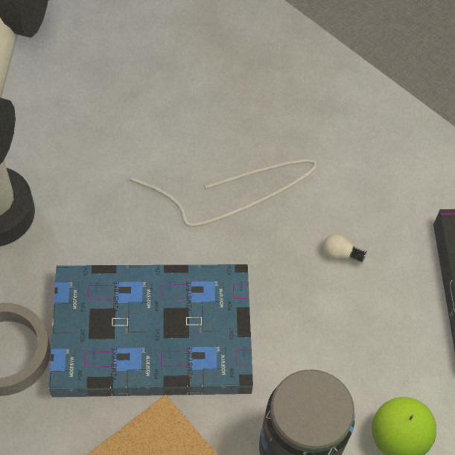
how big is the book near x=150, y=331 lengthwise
21 centimetres
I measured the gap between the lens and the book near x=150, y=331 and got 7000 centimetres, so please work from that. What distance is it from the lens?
I think there's been a mix-up: it looks like 100.9 centimetres, not 7000 centimetres.
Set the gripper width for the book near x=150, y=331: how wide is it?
14.7 centimetres
